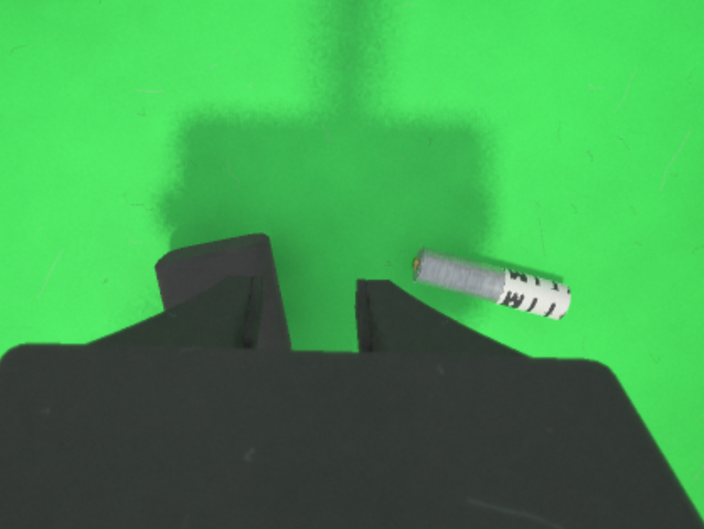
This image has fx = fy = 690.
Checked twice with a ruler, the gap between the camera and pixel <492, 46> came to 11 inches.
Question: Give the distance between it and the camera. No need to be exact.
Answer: The camera is 11 inches from pixel <492, 46>.

